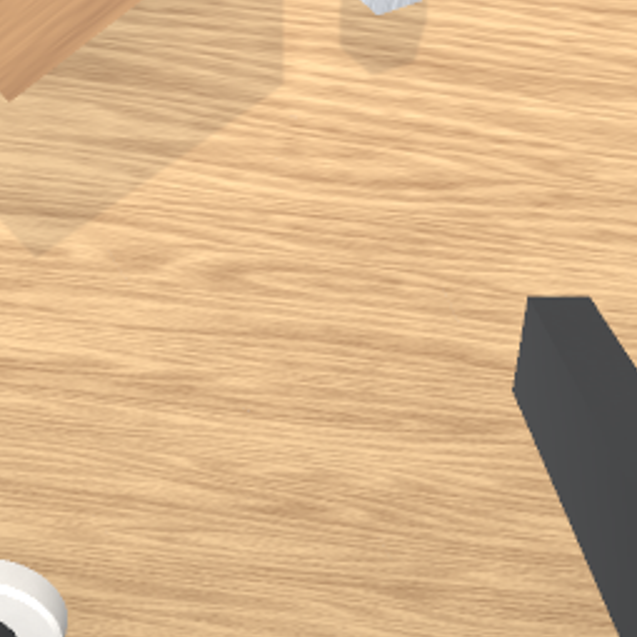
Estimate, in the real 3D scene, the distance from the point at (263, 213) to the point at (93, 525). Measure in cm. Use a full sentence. The straight-line distance between the point at (263, 213) and the point at (93, 525) is 21.6 cm.
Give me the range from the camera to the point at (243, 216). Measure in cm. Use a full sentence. Relative to the camera, the point at (243, 216) sits at a depth of 43.1 cm.
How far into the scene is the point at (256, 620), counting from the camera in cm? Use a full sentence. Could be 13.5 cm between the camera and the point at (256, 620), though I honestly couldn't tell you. Seen from the camera, the point at (256, 620) lies at a depth of 57.5 cm.
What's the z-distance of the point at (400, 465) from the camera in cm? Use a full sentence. The z-distance from the camera to the point at (400, 465) is 51.8 cm.
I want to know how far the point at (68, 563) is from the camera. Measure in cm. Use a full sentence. In camera coordinates, the point at (68, 563) has a depth of 54.1 cm.
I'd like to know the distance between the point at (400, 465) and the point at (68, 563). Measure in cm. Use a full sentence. In the real scene, the point at (400, 465) and the point at (68, 563) are separated by 19.9 cm, point to point.
